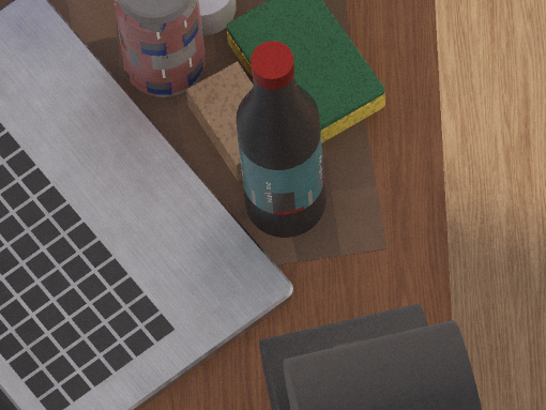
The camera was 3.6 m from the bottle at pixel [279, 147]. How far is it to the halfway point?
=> 1.8 m
